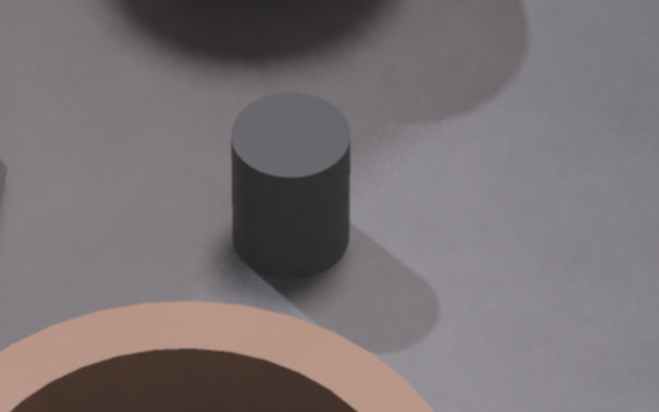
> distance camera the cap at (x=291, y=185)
I'd estimate 101 cm.
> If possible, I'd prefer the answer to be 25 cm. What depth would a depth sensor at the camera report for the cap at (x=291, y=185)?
It's roughly 101 cm from the lens.
